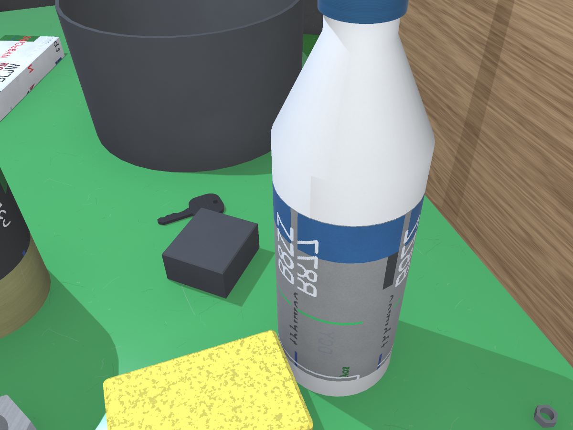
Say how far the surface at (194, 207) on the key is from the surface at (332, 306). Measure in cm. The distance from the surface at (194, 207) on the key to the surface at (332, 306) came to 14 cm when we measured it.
From what you told me, 14 cm.
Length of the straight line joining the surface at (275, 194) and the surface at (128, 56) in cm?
Straight line: 15.4 cm.
